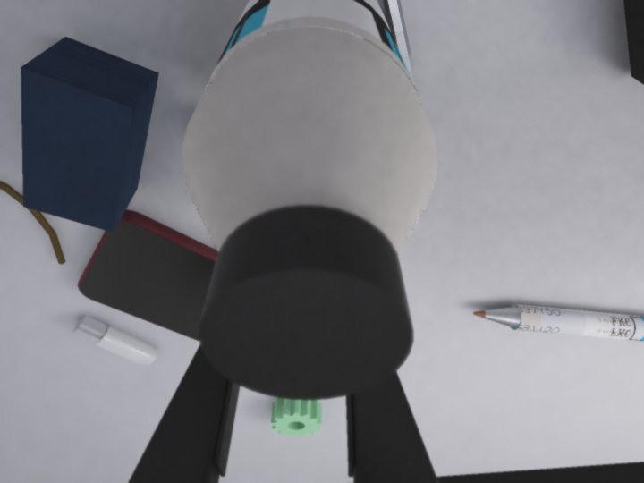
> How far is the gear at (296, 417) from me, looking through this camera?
Maybe 32.4 centimetres.
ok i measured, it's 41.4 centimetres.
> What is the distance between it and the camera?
Depth: 41.4 centimetres.
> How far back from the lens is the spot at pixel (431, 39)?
That's 21.3 centimetres.
